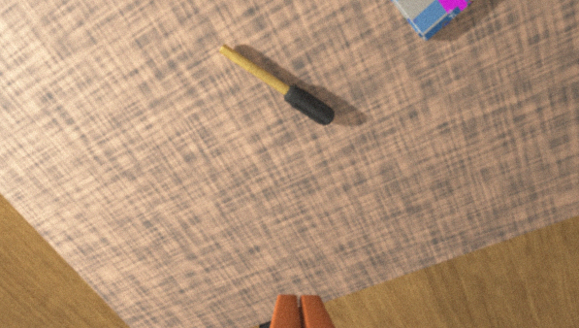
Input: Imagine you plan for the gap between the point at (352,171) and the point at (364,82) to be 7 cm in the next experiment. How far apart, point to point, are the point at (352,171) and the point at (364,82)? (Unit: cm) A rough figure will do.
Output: 9 cm.
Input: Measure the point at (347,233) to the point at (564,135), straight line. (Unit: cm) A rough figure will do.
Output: 22 cm.
